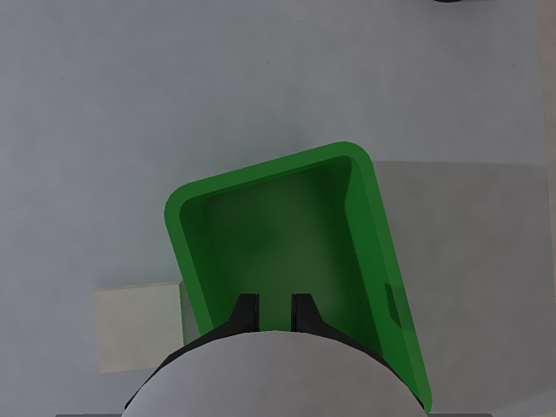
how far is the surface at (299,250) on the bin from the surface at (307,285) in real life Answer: 30 mm
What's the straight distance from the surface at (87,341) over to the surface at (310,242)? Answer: 192 mm
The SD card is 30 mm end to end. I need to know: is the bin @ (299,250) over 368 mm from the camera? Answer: No
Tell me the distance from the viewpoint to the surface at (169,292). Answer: 219 mm
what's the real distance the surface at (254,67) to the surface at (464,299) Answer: 269 mm
